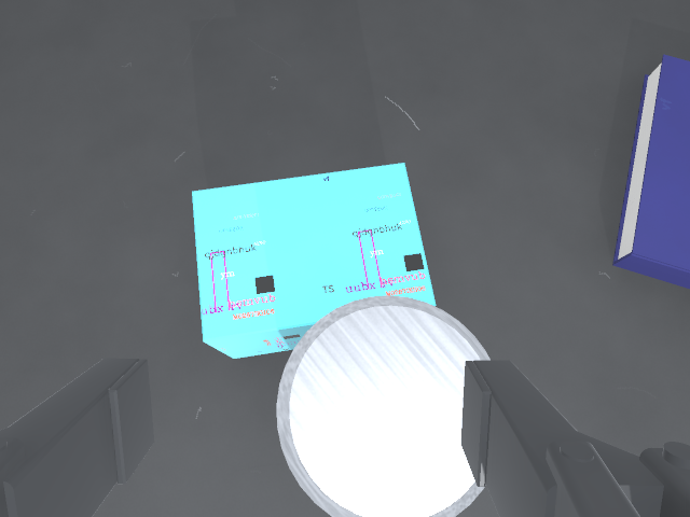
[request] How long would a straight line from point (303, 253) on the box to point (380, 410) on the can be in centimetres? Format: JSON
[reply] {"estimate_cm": 9}
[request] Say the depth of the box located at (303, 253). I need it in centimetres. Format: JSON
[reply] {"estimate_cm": 21.1}
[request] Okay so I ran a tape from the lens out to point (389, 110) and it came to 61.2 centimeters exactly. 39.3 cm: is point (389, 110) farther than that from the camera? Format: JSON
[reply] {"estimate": true}
